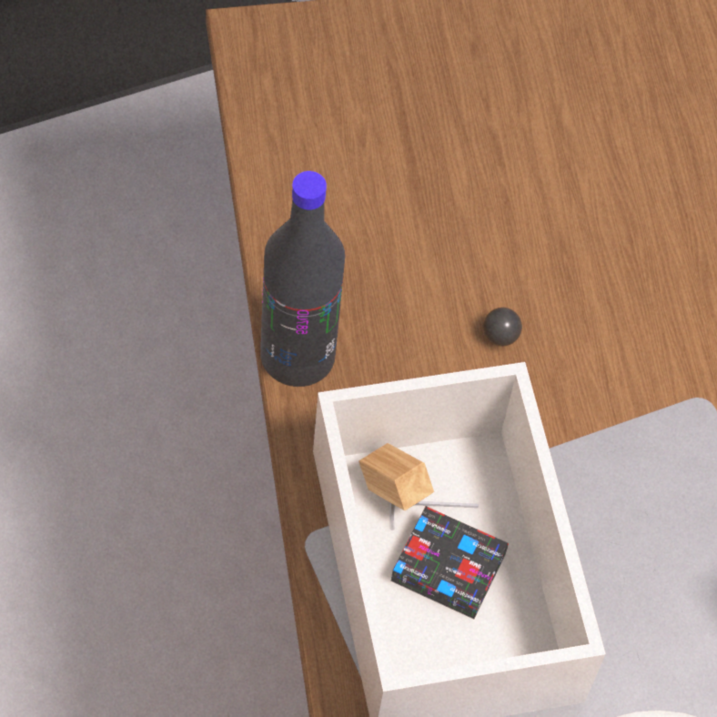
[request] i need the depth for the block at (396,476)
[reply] 197 cm.
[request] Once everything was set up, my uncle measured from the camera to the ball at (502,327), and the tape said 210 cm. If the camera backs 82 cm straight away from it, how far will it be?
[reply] 292 cm.
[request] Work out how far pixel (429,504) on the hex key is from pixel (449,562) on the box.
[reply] 8 cm.
